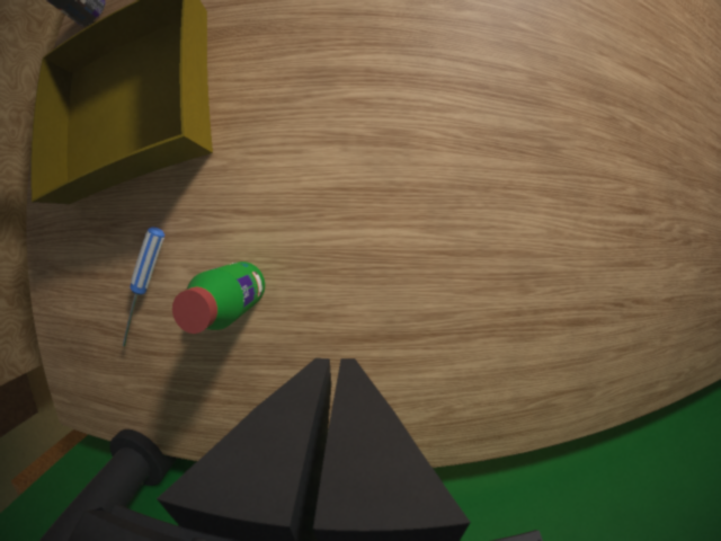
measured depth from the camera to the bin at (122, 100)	28.5 cm
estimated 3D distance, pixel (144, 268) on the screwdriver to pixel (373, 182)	25.5 cm
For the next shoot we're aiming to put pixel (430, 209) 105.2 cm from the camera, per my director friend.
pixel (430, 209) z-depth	32.1 cm
